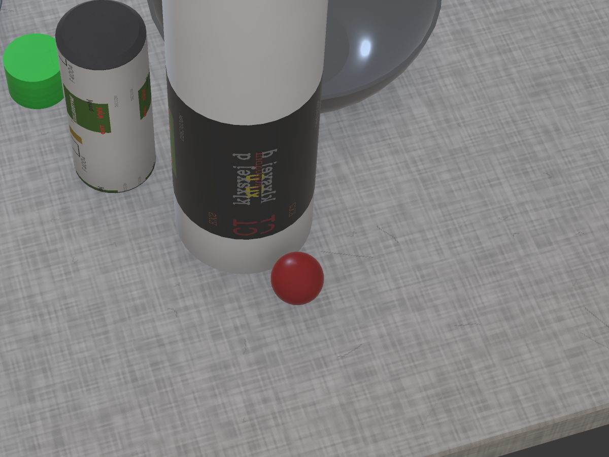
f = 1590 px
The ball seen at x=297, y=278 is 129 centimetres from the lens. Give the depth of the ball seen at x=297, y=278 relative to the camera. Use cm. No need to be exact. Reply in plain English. It's 129 centimetres, as stated.
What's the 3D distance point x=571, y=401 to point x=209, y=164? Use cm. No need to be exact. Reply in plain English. It comes to 35 centimetres.
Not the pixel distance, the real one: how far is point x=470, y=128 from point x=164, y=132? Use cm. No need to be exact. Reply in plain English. I get 28 centimetres.
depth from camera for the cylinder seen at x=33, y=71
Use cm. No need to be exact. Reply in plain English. 140 centimetres.
